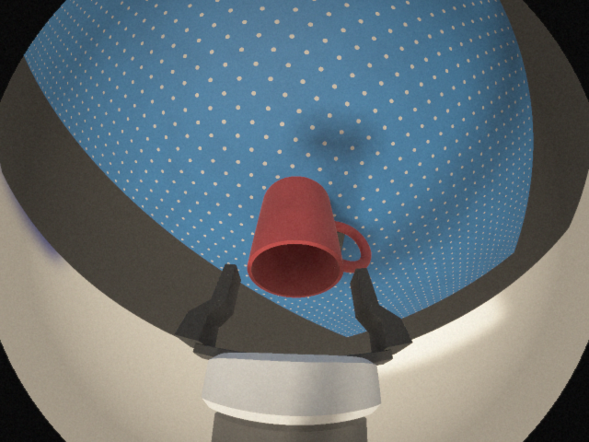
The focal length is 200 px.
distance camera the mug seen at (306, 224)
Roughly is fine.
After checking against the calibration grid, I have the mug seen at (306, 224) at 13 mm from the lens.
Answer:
I think there's been a mix-up: it looks like 13 centimeters, not 13 mm.
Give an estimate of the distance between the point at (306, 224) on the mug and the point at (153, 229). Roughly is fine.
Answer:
155 centimeters
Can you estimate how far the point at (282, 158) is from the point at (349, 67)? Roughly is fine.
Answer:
10 centimeters
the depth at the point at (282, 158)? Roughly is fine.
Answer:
17 centimeters
